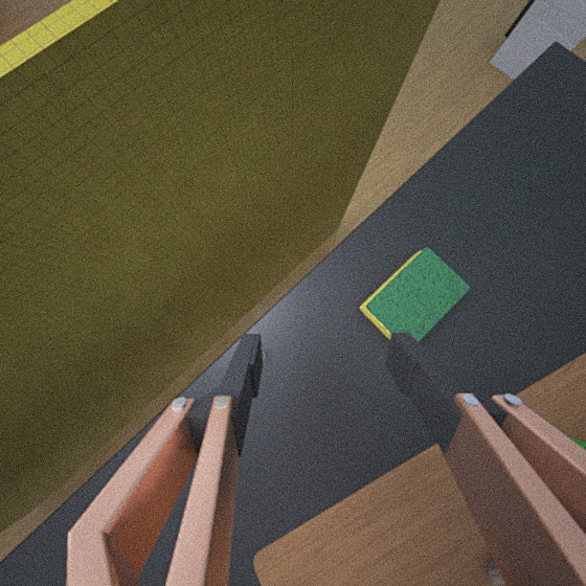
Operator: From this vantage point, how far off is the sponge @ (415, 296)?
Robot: Looks like 226 mm.
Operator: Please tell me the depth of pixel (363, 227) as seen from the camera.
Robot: Around 266 mm.
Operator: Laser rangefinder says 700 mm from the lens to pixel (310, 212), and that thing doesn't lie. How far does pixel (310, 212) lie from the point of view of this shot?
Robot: Using the given value, 700 mm.
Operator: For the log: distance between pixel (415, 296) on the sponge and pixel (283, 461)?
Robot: It comes to 219 mm.
